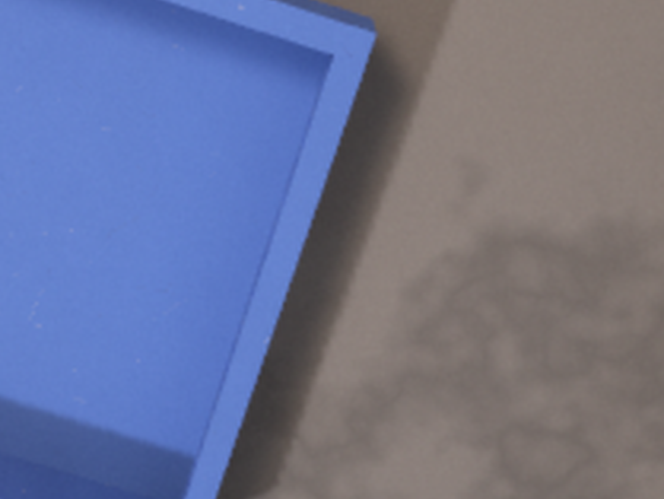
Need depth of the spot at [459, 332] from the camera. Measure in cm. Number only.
23.7
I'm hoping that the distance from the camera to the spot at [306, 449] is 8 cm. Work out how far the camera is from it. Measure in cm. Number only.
24.8
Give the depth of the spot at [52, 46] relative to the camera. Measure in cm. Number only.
21.1
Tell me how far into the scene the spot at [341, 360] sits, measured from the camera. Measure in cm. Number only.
24
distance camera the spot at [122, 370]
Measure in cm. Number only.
23.7
